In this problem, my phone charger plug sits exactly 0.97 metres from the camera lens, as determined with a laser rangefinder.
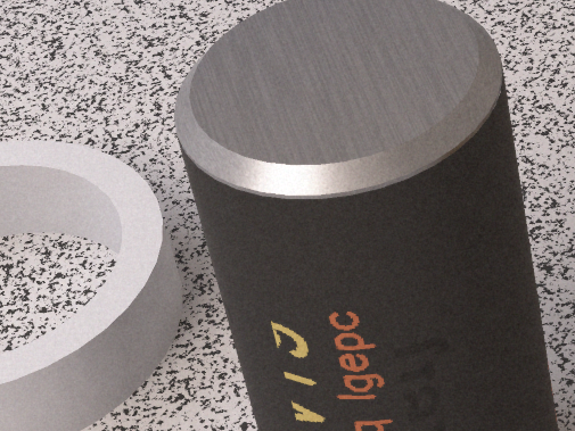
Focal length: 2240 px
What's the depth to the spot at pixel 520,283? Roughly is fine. ~0.46 metres
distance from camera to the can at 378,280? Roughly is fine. ~0.43 metres
